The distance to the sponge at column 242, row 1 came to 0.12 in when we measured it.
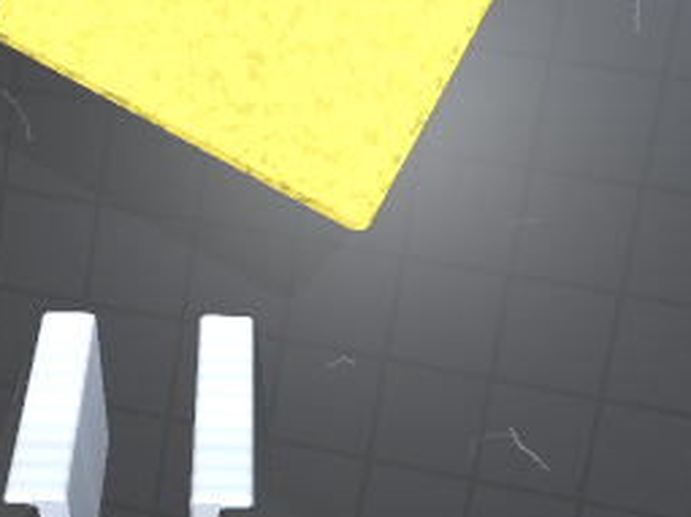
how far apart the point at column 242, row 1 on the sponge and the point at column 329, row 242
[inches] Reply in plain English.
My estimate is 2.7 in.

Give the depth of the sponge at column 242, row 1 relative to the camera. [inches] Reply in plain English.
That 0.12 in doesn't fit this picture. I'd estimate 8.2 in.

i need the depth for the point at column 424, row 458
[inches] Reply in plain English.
Close to 10.1 in.

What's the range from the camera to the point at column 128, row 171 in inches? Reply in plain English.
9.9 in from the camera.

